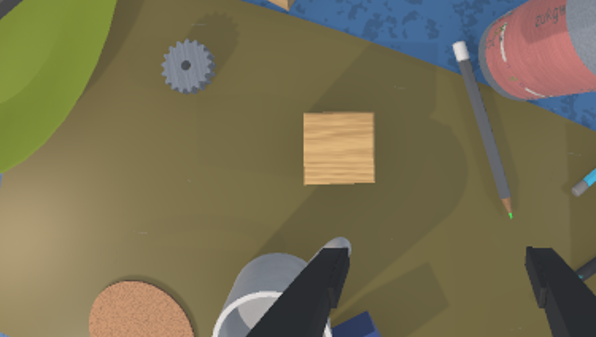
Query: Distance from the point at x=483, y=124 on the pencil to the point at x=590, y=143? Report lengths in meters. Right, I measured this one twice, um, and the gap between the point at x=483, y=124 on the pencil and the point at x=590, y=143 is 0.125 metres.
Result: 0.125 metres
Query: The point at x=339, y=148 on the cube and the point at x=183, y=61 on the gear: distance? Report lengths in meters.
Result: 0.152 metres
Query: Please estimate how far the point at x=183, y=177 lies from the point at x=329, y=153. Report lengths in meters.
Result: 0.14 metres
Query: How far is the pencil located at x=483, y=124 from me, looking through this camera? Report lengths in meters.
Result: 0.392 metres
